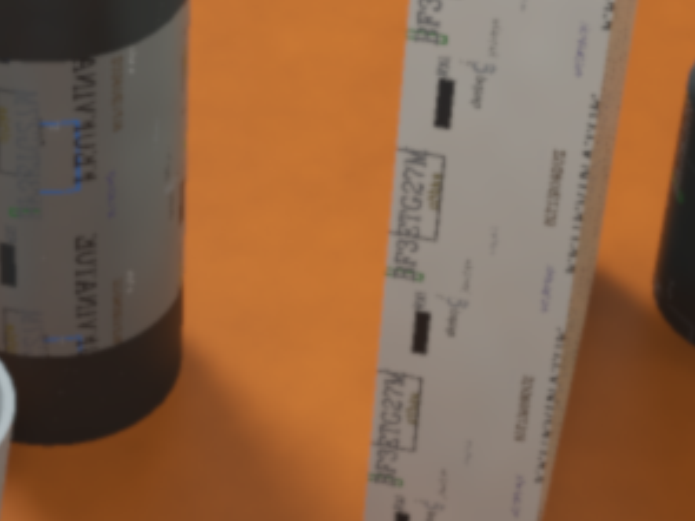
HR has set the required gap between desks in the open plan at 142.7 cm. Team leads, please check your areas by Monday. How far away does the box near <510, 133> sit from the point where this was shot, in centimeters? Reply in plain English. It's about 70.7 cm away.
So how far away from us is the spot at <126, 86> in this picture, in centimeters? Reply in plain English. Roughly 77.6 cm.
